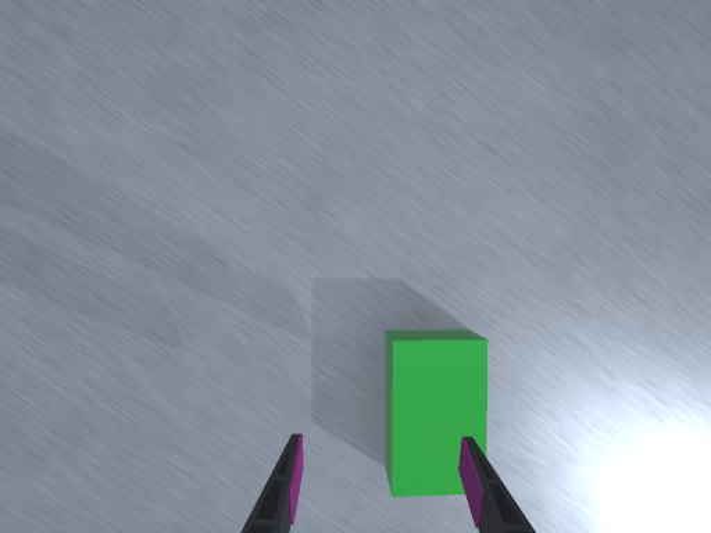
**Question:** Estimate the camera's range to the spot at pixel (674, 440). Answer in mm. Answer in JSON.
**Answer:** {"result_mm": 207}

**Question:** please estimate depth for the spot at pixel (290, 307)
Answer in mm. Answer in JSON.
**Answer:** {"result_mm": 194}

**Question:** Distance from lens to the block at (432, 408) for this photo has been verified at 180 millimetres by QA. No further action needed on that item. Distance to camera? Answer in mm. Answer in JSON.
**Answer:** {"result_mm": 180}

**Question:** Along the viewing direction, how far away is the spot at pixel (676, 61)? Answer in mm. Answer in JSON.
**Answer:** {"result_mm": 208}

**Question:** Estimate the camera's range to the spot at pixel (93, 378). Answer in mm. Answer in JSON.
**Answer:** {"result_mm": 195}

